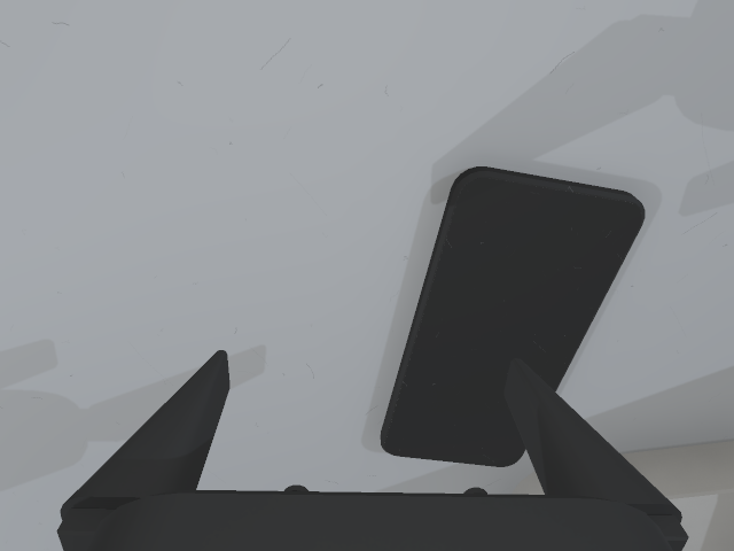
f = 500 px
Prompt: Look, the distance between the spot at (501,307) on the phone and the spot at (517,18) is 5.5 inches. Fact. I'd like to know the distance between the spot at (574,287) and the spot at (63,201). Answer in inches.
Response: Approximately 10.4 inches

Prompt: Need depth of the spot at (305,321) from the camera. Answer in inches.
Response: Approximately 11.4 inches

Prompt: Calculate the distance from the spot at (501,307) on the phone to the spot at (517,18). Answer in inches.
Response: 5.5 inches

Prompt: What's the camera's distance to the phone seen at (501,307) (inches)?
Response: Approximately 10.8 inches

